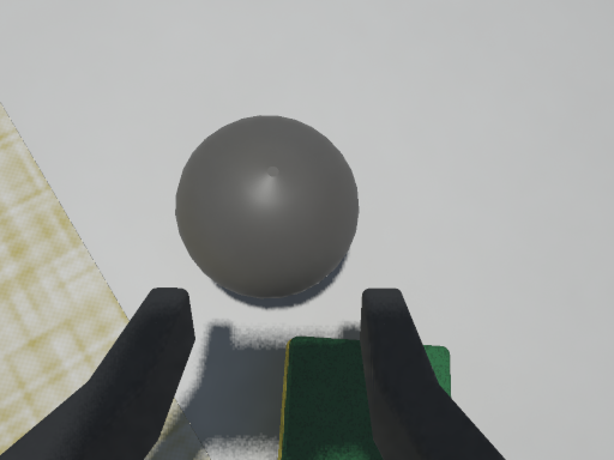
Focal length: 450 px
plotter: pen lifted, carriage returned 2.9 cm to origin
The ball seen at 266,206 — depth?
13.5 cm
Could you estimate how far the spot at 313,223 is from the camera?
14 cm
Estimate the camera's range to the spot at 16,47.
21.1 cm
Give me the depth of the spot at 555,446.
18.9 cm
